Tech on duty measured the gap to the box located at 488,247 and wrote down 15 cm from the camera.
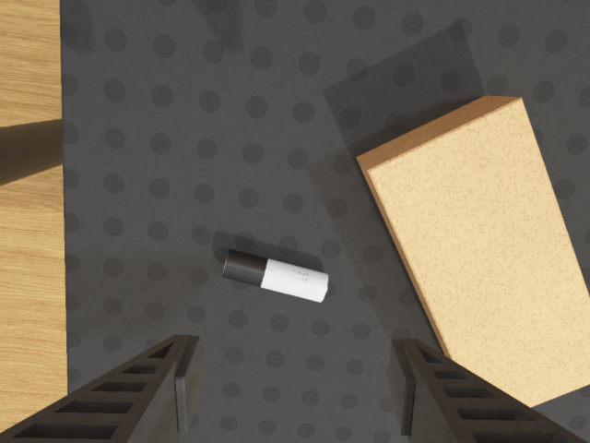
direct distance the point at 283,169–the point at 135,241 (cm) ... 6.2
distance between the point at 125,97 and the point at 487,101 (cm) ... 12.1
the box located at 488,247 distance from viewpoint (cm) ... 15
